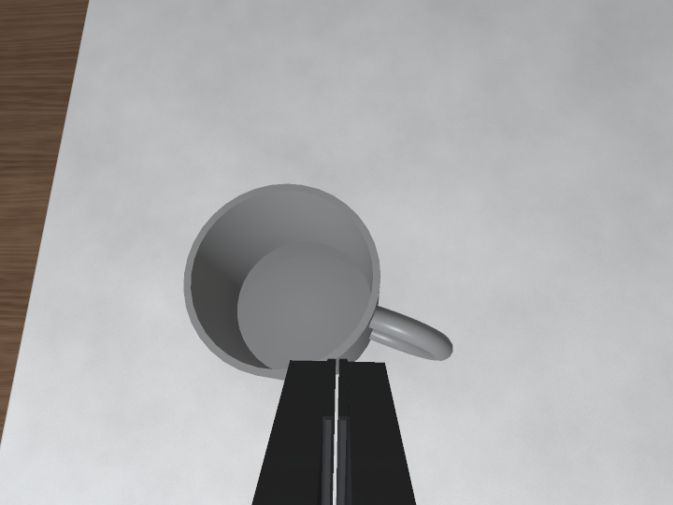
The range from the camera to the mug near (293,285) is 26.7 cm.
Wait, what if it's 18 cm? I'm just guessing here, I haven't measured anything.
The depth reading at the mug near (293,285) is 26.7 cm.
